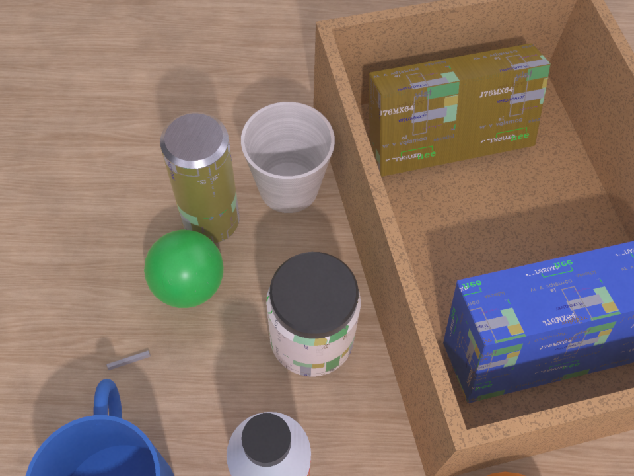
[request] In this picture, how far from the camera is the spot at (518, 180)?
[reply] about 724 mm
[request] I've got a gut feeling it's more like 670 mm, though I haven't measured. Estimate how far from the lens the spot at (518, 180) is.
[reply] about 724 mm
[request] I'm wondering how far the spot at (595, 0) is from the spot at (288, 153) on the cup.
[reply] about 311 mm
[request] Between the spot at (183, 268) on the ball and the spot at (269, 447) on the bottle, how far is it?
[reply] about 200 mm
